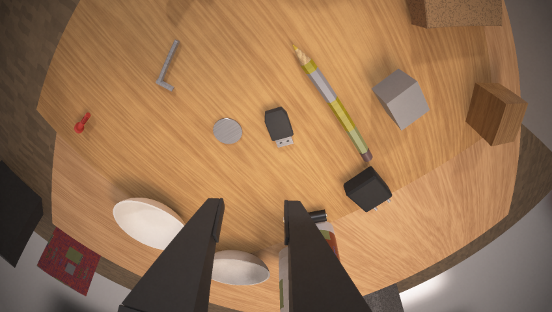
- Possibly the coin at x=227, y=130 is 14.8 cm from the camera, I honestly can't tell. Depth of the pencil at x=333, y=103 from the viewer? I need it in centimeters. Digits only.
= 16.7
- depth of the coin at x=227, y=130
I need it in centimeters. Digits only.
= 18.9
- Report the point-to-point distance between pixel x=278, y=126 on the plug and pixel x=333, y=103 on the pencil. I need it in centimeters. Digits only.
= 4.7
